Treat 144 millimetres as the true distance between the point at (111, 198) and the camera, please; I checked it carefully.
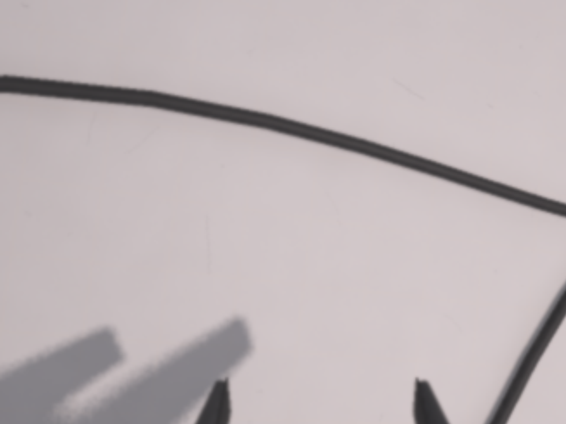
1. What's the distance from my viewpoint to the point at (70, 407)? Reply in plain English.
Depth: 138 millimetres.
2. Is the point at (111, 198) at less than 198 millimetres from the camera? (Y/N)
Y.
